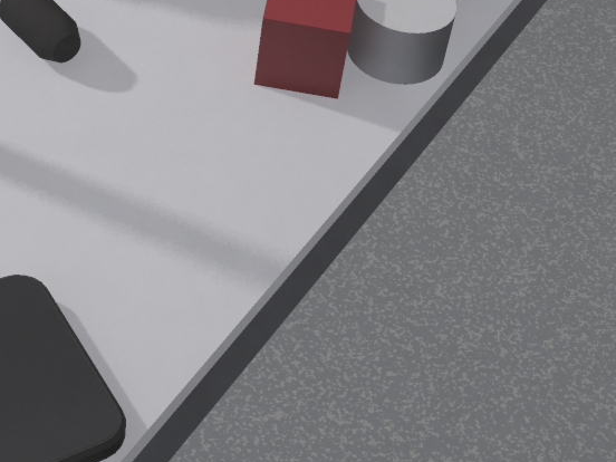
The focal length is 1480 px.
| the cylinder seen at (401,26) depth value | 54.5 cm |
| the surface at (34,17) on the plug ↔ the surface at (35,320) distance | 13.4 cm |
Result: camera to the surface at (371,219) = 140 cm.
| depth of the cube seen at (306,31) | 51.5 cm |
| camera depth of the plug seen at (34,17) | 51.9 cm |
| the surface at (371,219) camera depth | 140 cm |
